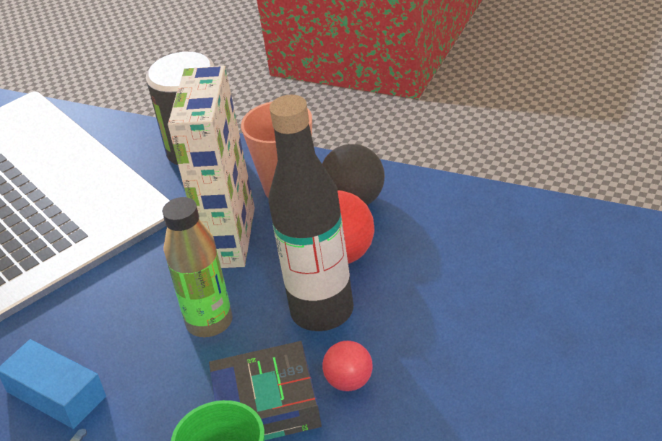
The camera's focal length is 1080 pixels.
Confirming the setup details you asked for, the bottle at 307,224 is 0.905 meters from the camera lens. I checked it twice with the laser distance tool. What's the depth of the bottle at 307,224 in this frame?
0.905 meters
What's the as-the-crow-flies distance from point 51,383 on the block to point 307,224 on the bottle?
About 0.263 meters
